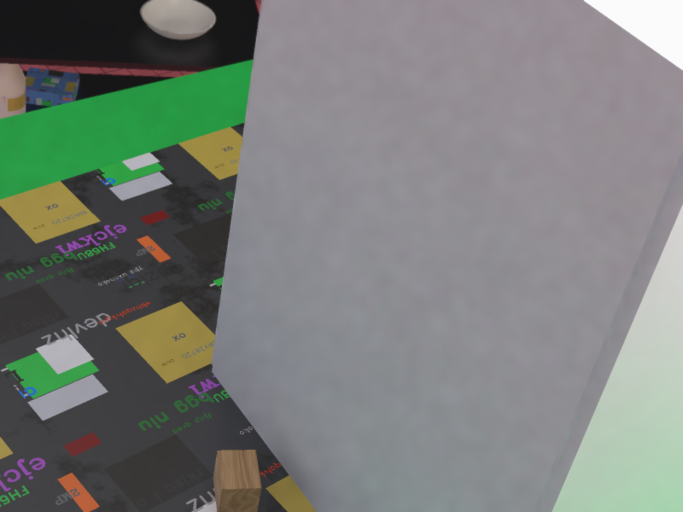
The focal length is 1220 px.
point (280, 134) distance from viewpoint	70 centimetres.
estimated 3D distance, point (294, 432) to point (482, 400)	21 centimetres.
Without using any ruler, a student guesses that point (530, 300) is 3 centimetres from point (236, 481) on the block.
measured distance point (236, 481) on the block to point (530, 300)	28 centimetres.
